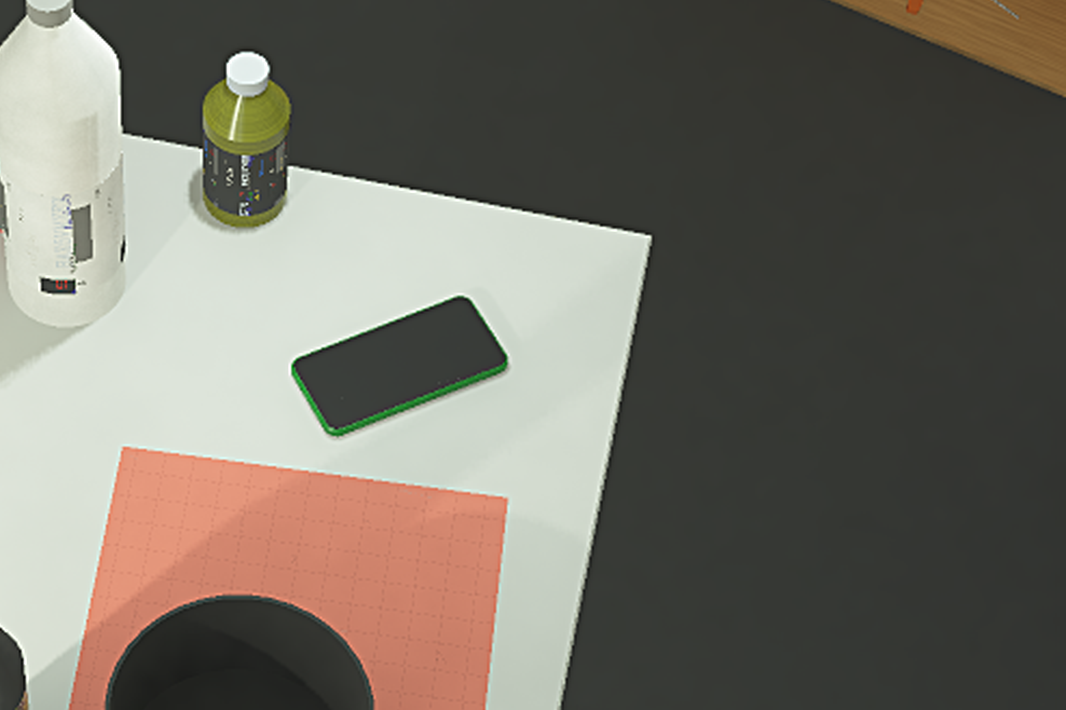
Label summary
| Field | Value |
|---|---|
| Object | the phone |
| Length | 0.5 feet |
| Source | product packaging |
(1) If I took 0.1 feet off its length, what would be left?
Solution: That comes to 0.4 feet.
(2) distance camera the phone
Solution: The camera is 6.8 feet from the phone.
